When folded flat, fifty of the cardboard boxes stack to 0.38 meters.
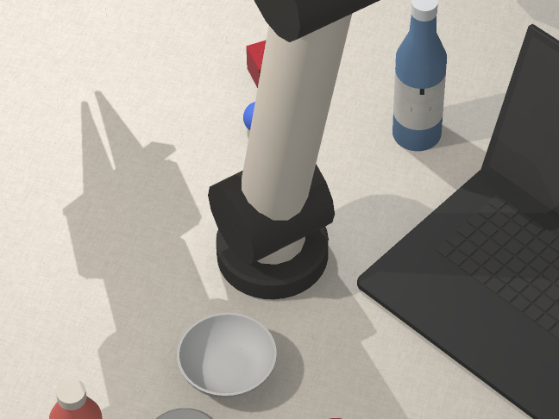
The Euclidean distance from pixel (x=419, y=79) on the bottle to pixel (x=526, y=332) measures 0.32 meters.
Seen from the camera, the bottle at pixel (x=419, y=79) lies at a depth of 2.39 meters.
